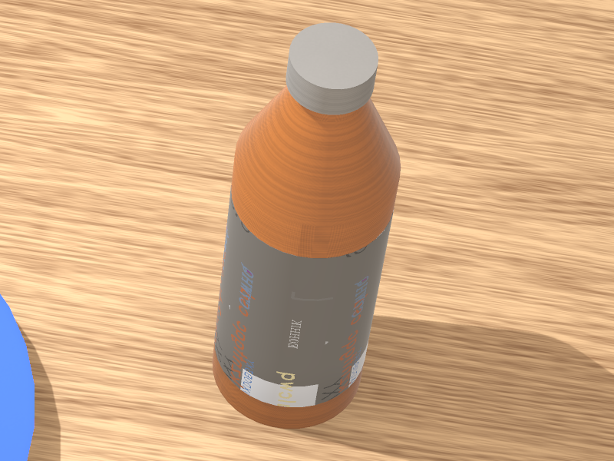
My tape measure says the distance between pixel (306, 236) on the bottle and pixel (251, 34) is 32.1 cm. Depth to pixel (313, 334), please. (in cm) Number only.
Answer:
120.4
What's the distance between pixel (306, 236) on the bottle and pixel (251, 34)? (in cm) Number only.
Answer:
32.1
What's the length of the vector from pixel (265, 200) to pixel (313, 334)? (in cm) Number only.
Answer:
9.5
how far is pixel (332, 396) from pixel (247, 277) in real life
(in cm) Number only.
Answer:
10.3
